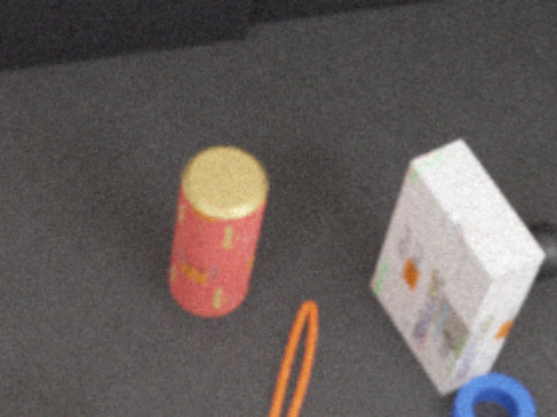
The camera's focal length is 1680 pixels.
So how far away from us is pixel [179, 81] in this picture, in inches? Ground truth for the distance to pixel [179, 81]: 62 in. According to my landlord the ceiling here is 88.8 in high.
62 in
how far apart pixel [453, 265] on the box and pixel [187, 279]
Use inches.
9 in
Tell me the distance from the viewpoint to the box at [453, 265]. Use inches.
51.8 in
